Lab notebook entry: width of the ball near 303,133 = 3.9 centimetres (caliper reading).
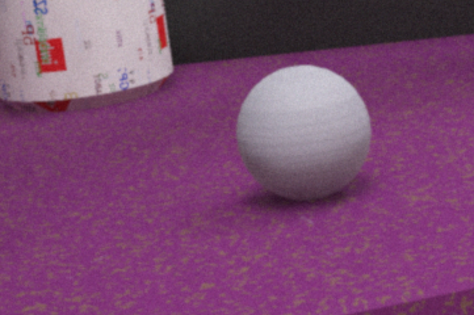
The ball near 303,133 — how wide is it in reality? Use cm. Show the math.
True size = 3.9 cm, as given
So the width is 3.9 cm.
